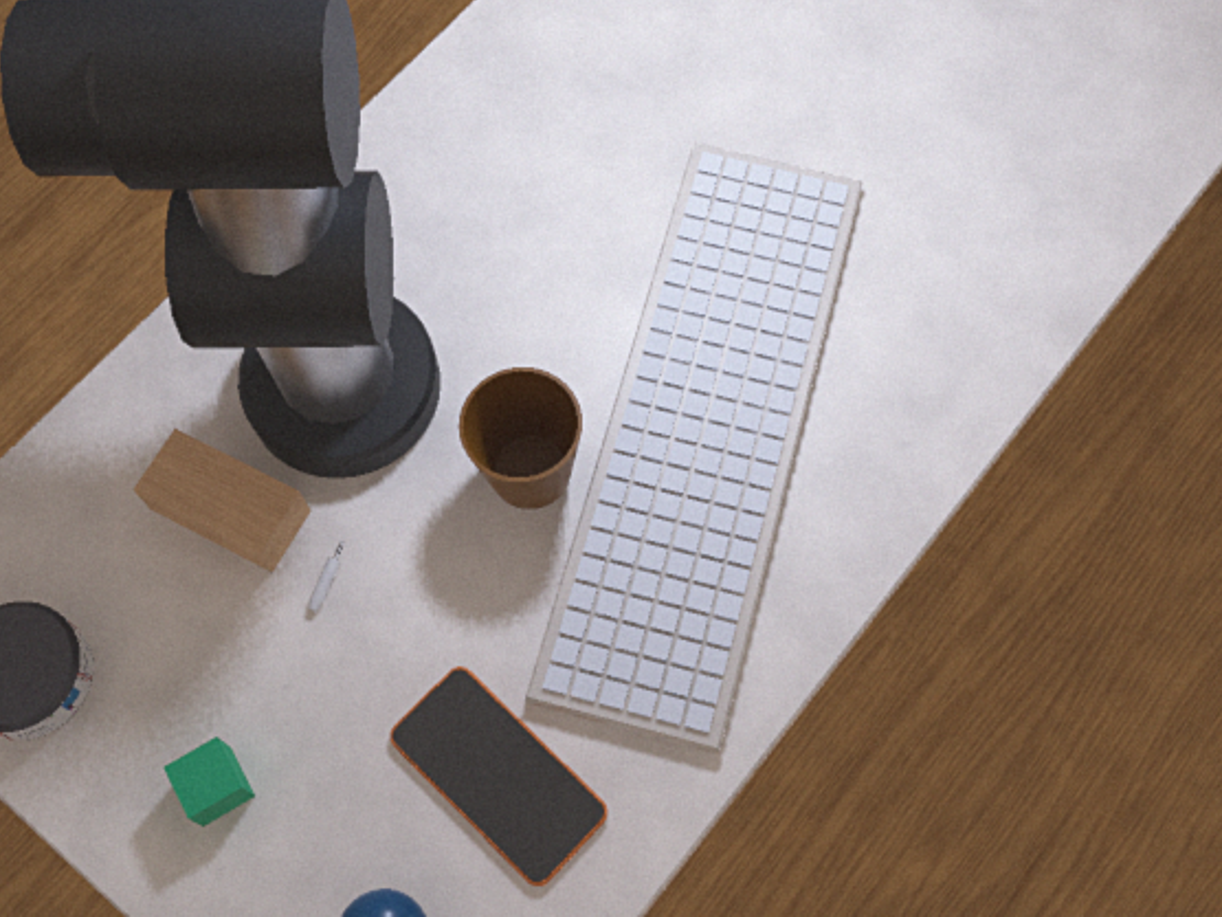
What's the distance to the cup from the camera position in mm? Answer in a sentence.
I'd estimate 1118 mm.

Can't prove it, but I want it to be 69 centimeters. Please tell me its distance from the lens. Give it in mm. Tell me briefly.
Somewhere near 1118 mm.

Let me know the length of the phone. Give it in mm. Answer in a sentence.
I'd put the phone at 140 mm.

